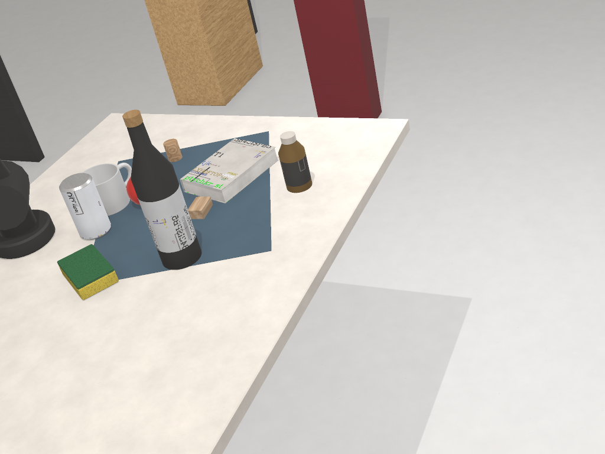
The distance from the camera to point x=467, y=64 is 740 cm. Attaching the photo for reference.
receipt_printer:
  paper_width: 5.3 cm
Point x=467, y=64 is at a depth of 740 cm.
